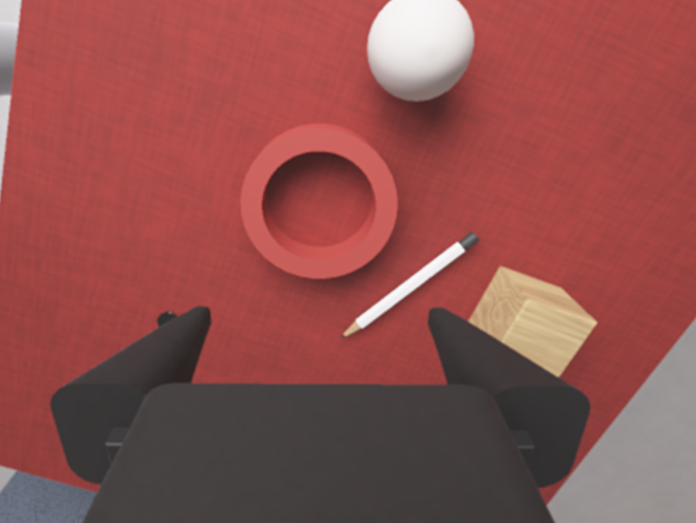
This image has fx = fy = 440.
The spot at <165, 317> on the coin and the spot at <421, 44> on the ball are 10.6 in apart.
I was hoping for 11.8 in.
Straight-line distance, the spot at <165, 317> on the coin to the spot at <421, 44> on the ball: 10.6 in.
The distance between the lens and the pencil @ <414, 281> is 13.1 in.
